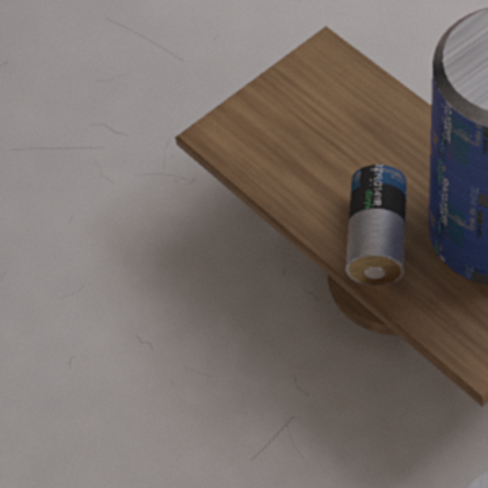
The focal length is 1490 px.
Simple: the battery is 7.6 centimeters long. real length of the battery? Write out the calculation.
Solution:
Real size = 7.6 cm (from the question)
There's nothing to calculate: the length is 7.6 cm.
